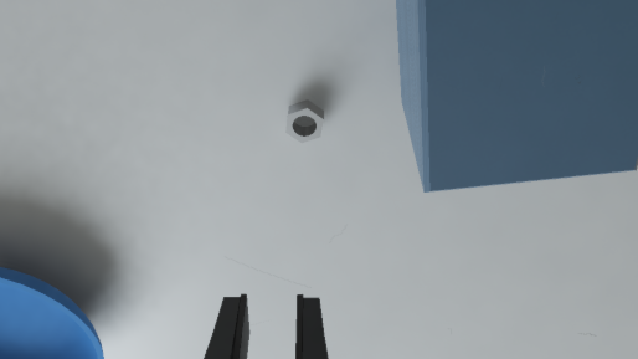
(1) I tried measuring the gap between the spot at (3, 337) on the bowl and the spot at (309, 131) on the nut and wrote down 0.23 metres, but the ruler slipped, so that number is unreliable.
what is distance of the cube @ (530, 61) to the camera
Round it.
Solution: Roughly 0.13 metres.
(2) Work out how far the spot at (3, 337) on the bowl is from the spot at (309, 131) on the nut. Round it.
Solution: I get 0.19 metres.
